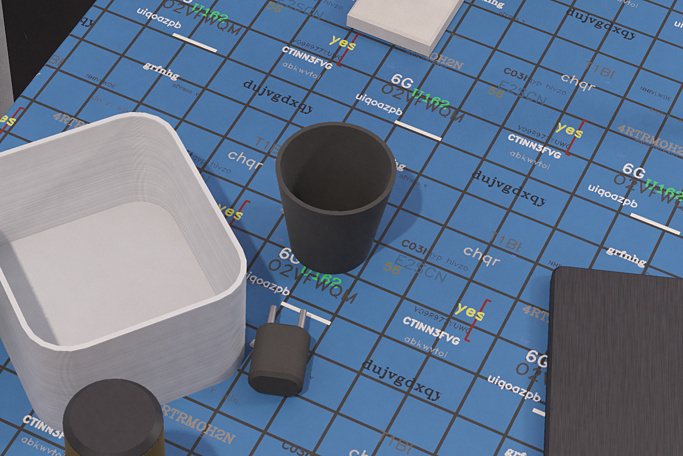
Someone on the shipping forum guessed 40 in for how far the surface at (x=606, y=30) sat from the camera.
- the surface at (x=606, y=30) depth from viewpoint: 55 in
